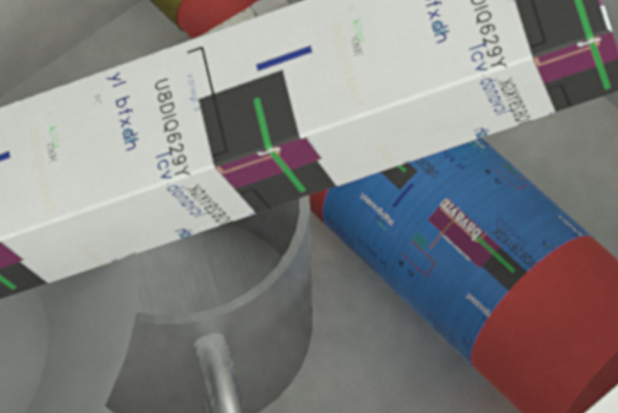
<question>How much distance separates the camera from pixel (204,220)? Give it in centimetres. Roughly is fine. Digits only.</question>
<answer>58</answer>
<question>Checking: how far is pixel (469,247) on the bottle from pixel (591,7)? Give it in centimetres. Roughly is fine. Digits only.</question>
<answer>13</answer>
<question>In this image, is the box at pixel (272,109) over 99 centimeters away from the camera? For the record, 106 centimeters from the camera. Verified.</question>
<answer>yes</answer>
